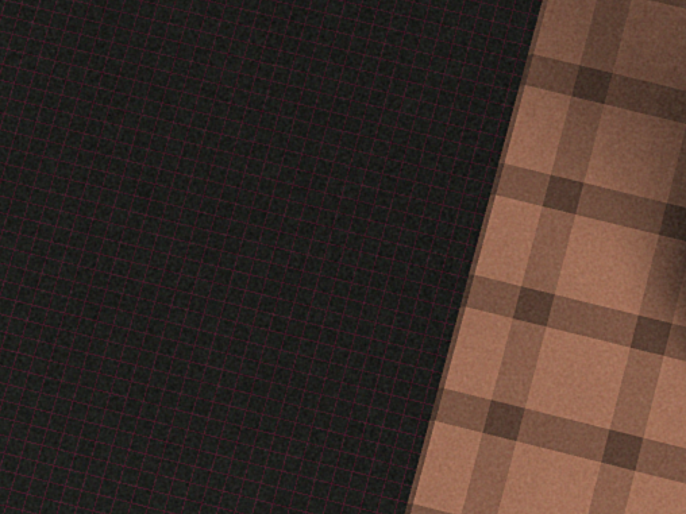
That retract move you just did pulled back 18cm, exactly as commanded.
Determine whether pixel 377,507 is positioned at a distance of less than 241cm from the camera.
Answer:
Yes
